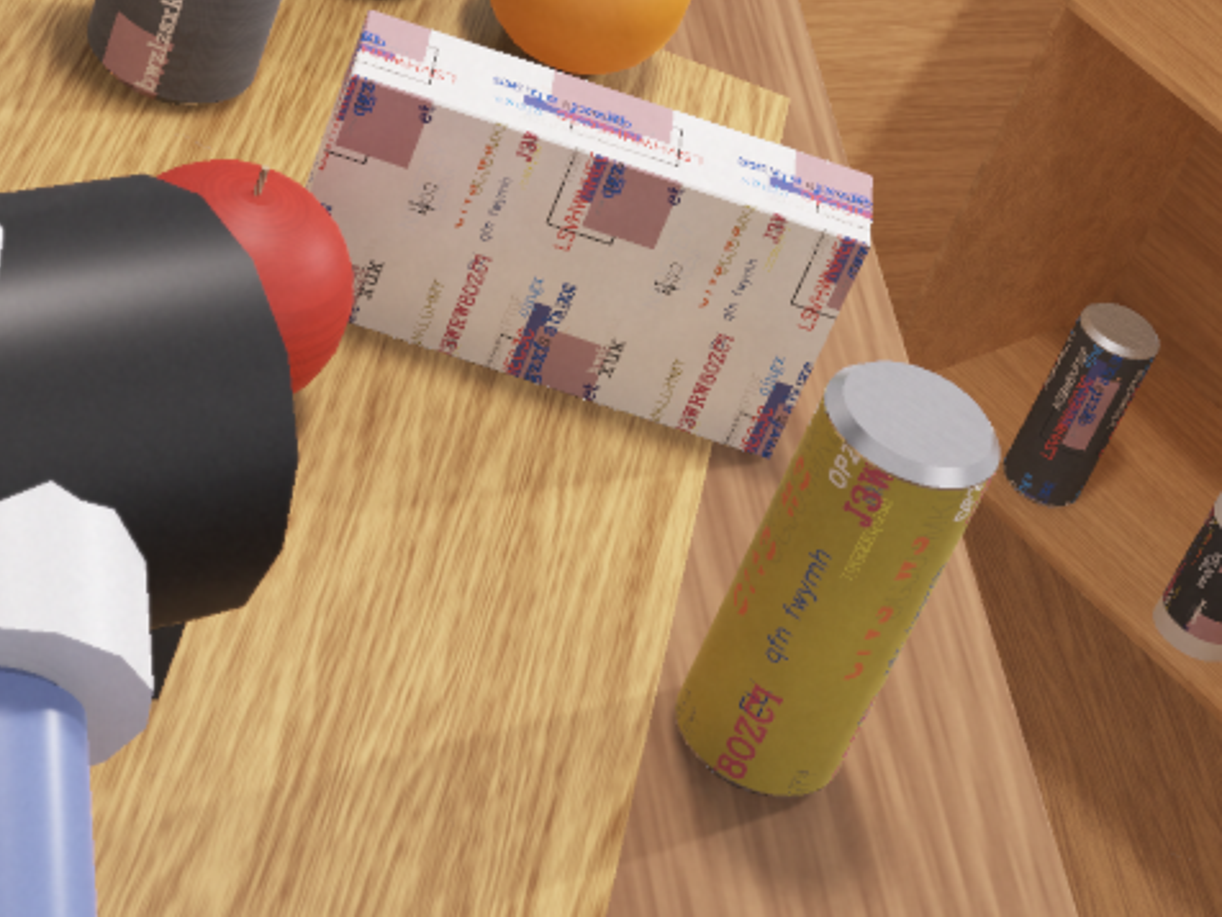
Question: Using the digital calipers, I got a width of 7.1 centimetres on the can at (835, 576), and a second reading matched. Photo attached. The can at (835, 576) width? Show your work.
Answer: Real size ≈ 7.1 cm (from the question)
No estimate is needed, so the answer is 7.1 cm.
